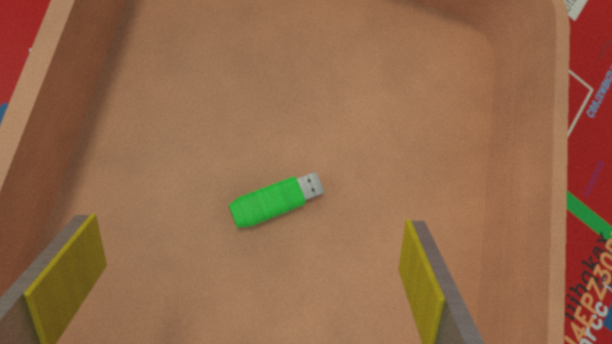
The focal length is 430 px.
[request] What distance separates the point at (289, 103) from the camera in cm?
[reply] 23.8 centimetres
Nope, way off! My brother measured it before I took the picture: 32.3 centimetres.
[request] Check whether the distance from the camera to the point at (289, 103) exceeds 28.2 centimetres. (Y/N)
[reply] Y
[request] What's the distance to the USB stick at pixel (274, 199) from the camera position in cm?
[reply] 28.9 centimetres
